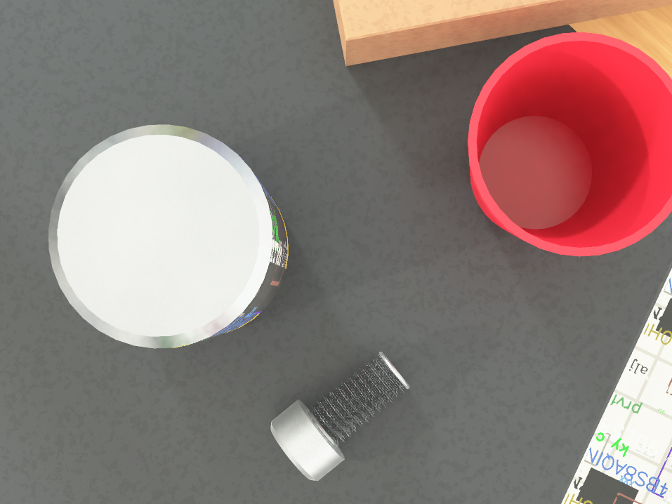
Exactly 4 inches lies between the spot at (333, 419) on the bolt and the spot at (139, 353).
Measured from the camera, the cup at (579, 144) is 20 inches away.
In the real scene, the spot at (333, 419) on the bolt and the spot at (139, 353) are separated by 4 inches, point to point.
